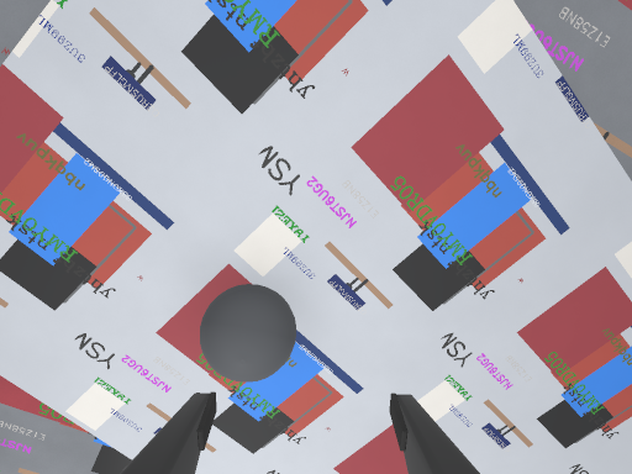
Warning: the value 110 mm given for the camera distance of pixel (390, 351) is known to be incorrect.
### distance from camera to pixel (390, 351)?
Approx. 270 mm

